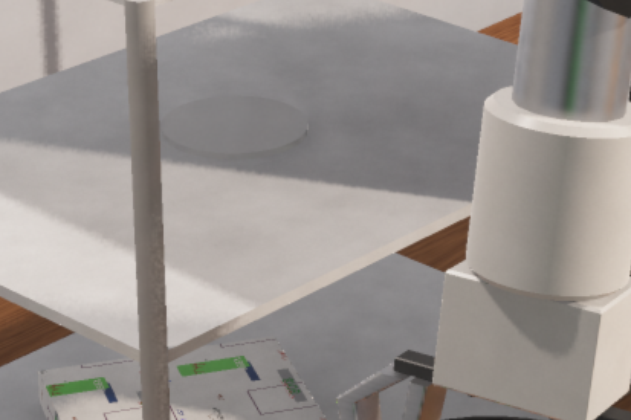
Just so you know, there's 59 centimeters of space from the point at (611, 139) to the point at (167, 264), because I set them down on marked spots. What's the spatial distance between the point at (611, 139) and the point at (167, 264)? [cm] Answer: 59
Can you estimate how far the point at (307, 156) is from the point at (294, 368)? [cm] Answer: 22
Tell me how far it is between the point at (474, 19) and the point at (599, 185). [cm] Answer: 178
